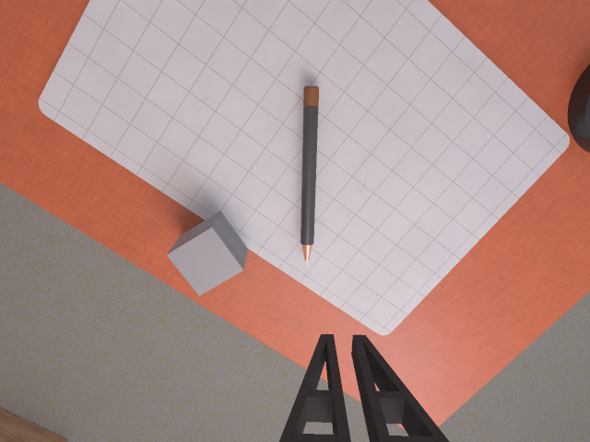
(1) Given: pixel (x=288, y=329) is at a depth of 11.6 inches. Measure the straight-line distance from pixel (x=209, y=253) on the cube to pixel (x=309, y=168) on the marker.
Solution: 3.3 inches
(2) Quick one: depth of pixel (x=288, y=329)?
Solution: 11.6 inches
